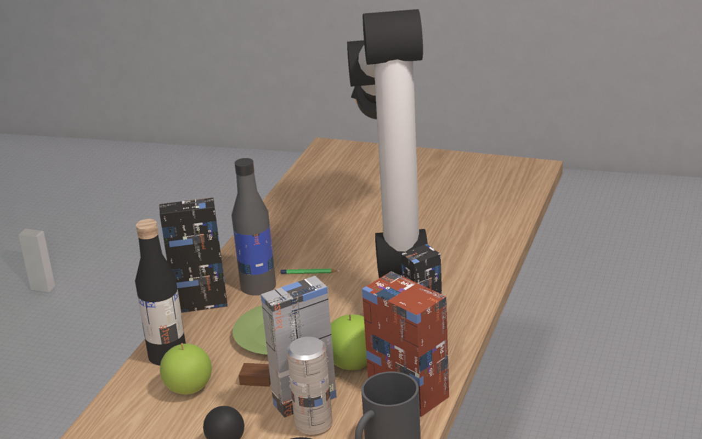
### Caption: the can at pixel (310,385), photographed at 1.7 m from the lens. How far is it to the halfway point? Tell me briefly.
That would be 0.85 m.

